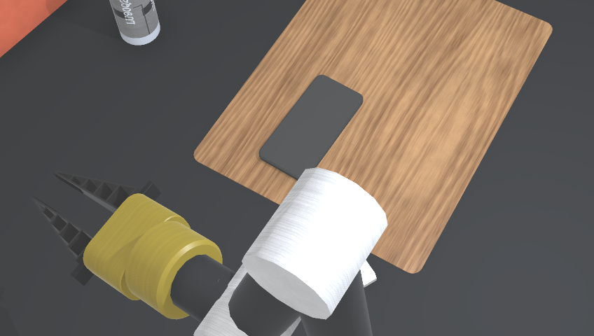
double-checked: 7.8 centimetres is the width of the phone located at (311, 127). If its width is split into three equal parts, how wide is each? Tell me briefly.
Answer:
That comes to 2.6 centimetres.
